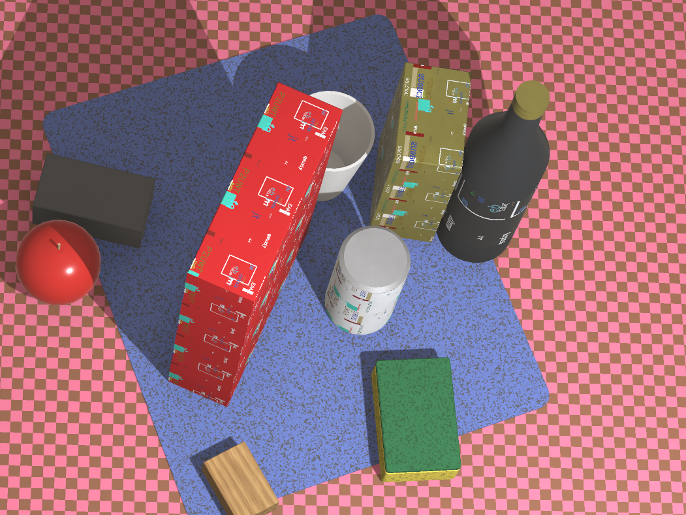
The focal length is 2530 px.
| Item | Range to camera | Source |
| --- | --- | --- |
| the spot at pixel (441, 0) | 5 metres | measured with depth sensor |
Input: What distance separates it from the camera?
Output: 5 metres
